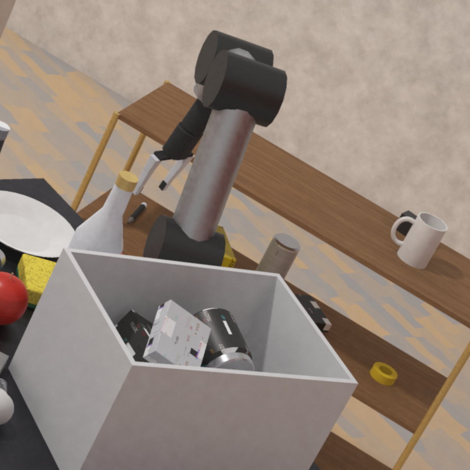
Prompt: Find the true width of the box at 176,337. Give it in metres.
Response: 0.08 m, roughly.

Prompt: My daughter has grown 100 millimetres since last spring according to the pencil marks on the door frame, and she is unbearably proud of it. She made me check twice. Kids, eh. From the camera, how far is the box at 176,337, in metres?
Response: The box at 176,337 sits about 2.42 m away.

